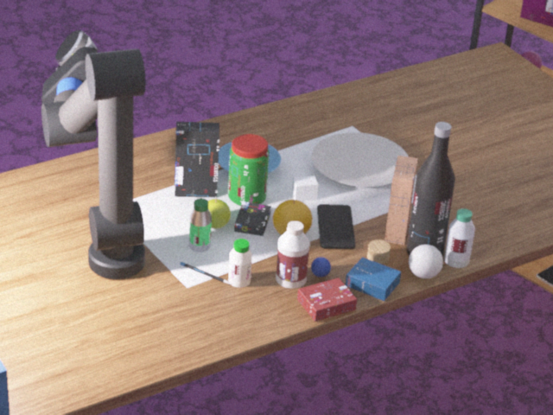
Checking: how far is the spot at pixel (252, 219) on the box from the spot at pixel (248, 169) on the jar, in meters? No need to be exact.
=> 0.1 m
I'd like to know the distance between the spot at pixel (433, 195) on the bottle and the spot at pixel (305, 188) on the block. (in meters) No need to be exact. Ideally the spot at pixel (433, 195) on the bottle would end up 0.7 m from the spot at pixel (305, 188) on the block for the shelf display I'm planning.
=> 0.3 m
